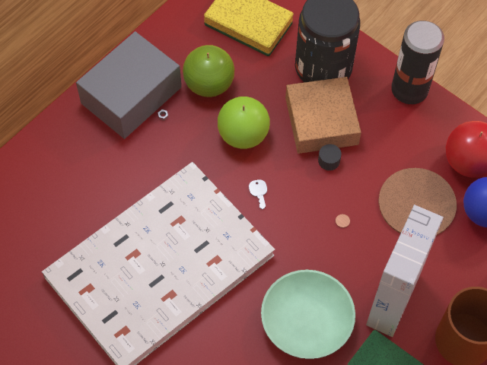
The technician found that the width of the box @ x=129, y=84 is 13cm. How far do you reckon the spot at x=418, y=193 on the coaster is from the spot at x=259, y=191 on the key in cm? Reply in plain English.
It comes to 22 cm.

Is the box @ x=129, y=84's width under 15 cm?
yep

